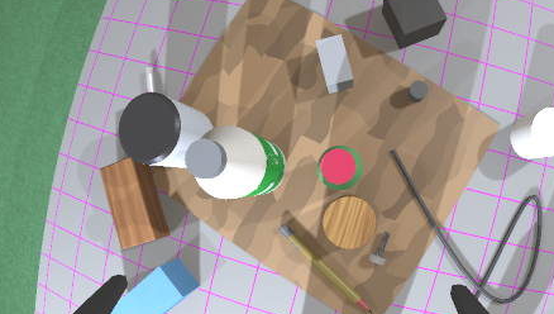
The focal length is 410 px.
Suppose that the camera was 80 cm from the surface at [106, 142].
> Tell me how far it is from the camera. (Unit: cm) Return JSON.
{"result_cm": 80}
